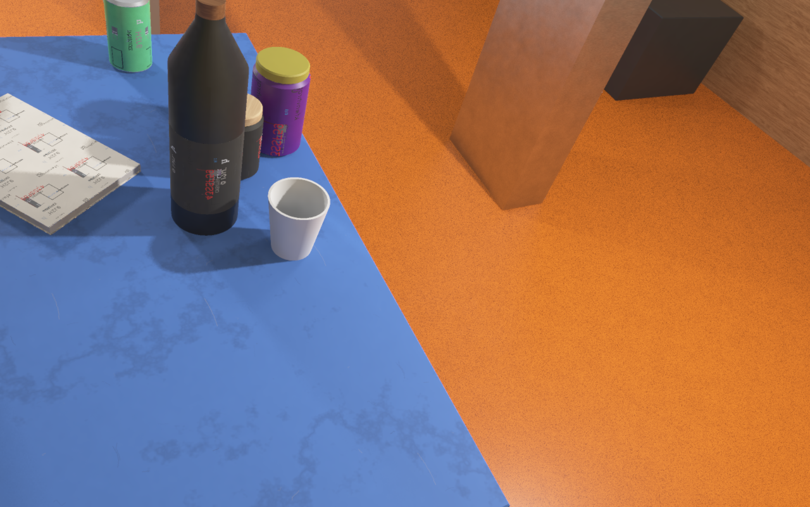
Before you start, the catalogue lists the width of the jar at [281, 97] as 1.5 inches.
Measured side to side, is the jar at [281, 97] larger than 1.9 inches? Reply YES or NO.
NO.
